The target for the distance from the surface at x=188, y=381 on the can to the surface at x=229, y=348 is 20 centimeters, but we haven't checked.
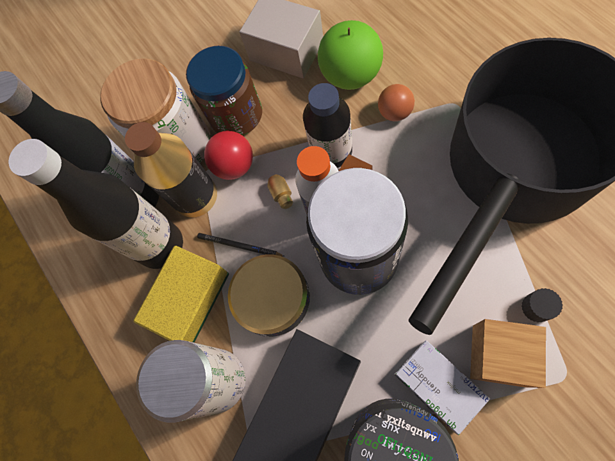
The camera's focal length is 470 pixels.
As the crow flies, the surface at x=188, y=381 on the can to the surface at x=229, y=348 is 12.8 centimeters.
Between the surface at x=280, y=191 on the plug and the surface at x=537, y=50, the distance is 31 centimeters.
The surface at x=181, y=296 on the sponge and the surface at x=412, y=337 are 24.8 centimeters apart.
